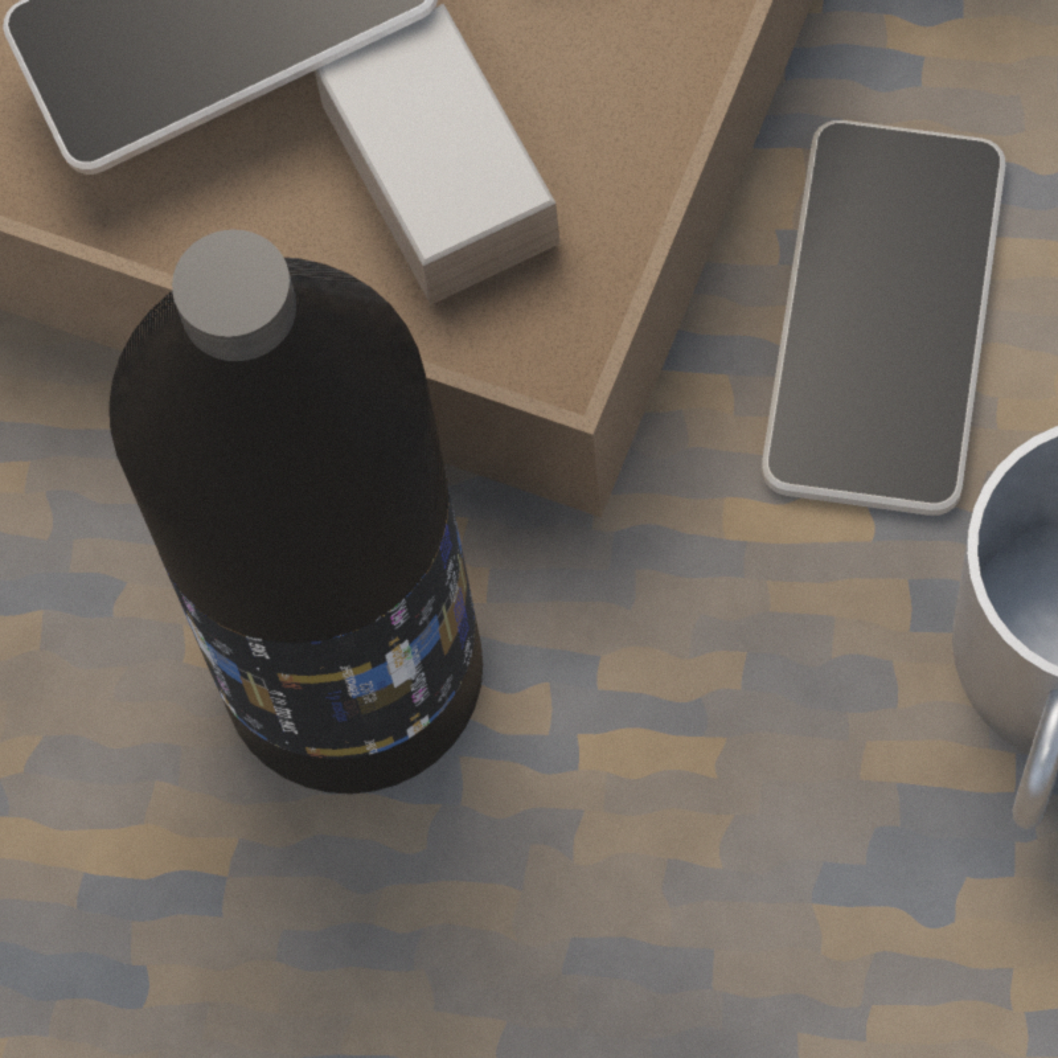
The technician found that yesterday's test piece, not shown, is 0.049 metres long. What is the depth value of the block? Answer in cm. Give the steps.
Real span ≈ 9.1 cm
Edge pixels: (377, 40), (502, 271)
Span in the image = √((502 − 377)² + (271 − 40)²) = 263 px
Focal length ≈ 3600 px
Depth = focal length × real span ÷ span in the image = 3600 × 9.1 ÷ 263 = 124.6 cm
